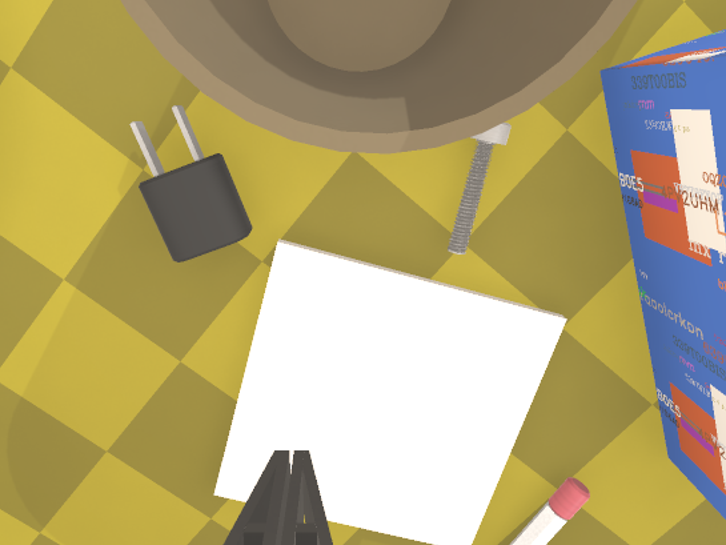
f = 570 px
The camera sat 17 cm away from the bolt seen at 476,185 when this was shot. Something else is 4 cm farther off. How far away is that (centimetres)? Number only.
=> 21
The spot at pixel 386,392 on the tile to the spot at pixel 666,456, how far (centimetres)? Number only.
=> 11
